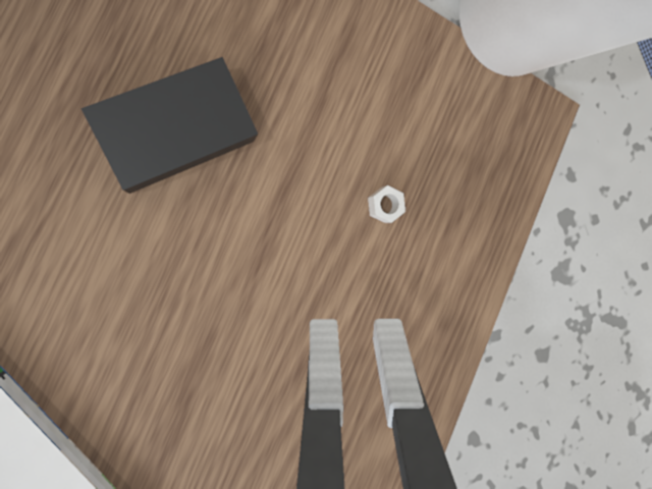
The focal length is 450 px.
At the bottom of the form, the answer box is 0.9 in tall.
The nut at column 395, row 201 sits 7.3 in from the camera.
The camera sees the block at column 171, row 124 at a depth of 6 in.
